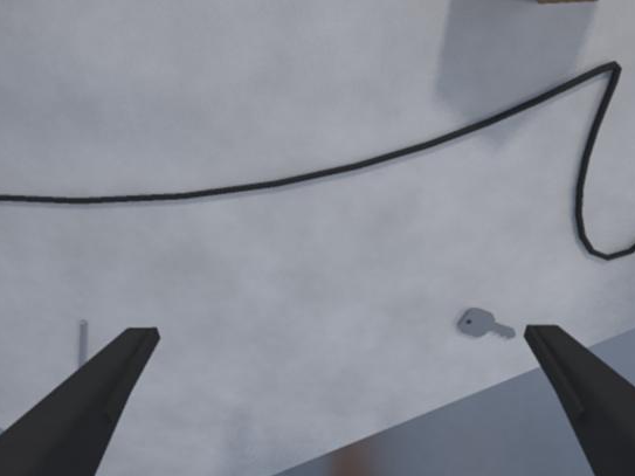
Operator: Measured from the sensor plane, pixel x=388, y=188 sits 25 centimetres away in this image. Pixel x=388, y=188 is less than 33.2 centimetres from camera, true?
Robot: yes
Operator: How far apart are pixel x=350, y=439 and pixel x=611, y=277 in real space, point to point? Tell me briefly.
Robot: 27.6 centimetres
